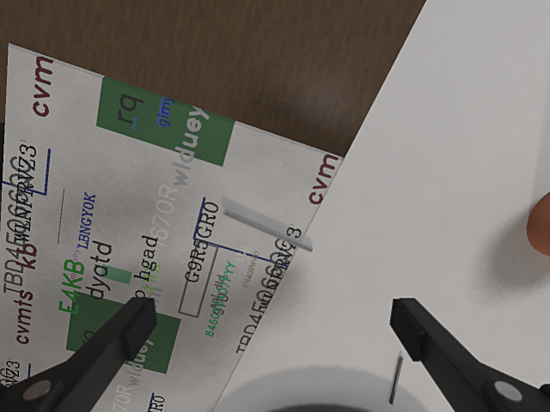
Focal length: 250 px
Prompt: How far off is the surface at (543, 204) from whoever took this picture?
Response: About 16 centimeters.

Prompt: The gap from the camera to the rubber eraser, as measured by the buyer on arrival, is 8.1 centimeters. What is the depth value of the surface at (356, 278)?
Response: About 17.8 centimeters.

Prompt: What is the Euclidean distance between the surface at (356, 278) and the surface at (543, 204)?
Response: About 12.9 centimeters.

